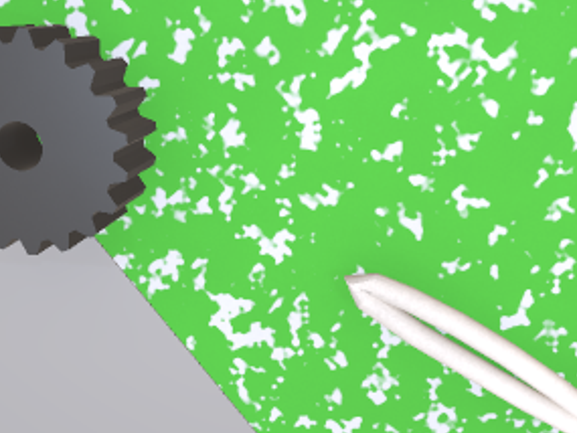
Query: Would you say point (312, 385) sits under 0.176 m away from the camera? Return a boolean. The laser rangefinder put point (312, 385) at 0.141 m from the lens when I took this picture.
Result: True.
